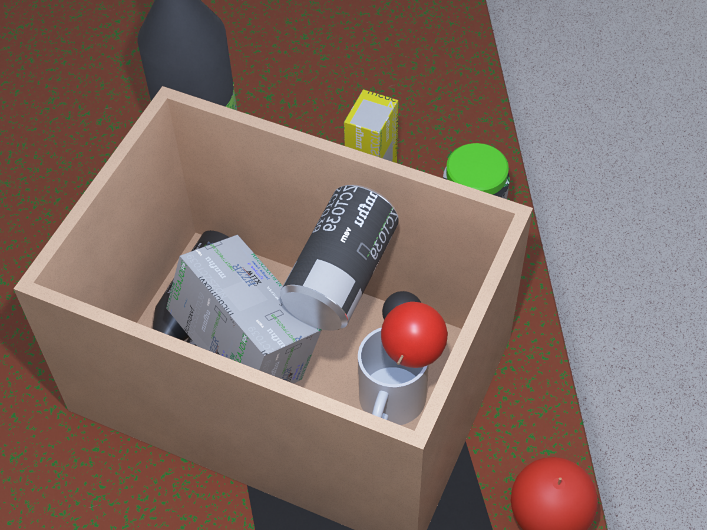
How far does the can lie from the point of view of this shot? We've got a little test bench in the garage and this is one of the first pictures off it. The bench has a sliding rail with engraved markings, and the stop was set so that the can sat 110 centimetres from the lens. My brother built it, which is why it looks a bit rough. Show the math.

Distance ≈ 110.0 cm (given)
No estimate is needed, so the answer is 110.0 cm.
